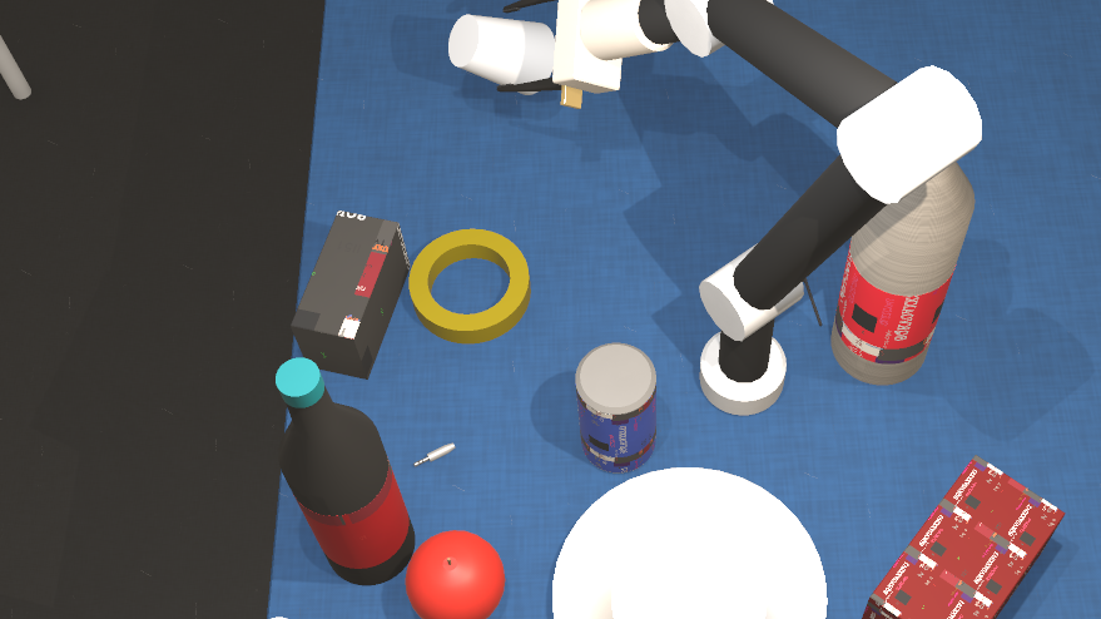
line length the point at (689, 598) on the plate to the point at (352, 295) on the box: 0.4 m
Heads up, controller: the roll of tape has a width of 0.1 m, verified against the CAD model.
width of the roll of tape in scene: 0.1 m
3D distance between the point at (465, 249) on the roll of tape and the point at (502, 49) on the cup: 0.2 m
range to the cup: 1.2 m
